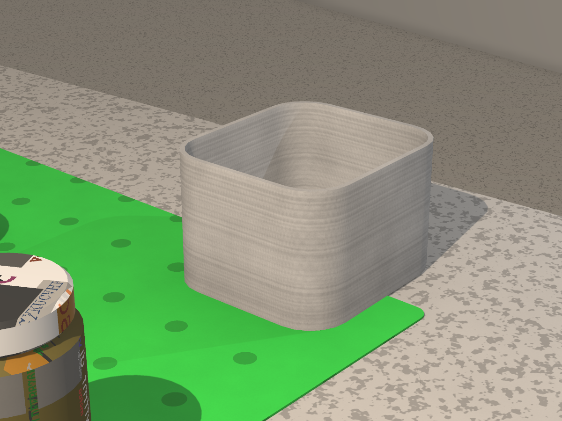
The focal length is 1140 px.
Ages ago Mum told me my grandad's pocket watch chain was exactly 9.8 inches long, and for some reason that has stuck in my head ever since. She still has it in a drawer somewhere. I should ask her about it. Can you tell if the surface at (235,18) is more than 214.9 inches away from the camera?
no
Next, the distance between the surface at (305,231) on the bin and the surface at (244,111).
about 102.8 inches
